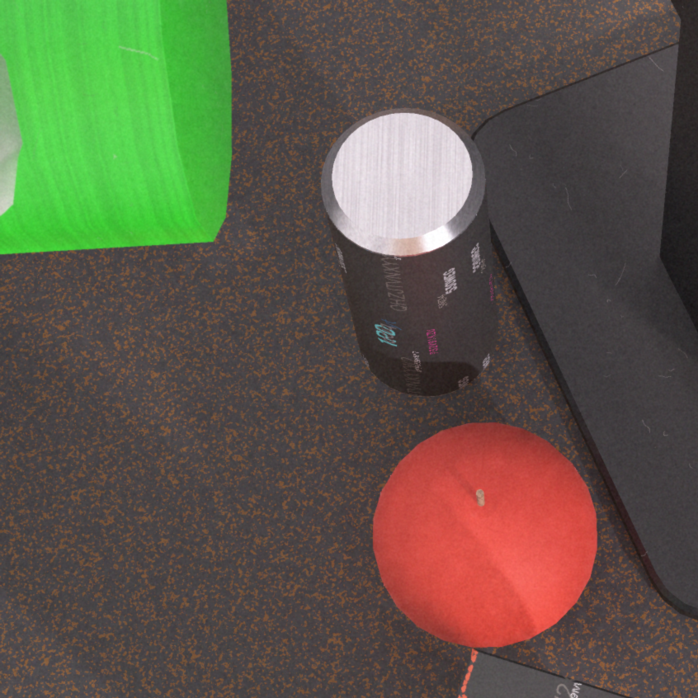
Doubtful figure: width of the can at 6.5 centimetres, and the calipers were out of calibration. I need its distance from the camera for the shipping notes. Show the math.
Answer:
Actual span: about 5.2 cm
Edges: (340, 271), (489, 234)
Span in pixels = sqrt((489 - 340)^2 + (271 - 234)^2) = 154 px
Focal length: about 2120 px
Depth = focal length * actual span / span in pixels = 2120 * 5.2 / 154 = 71.6 cm
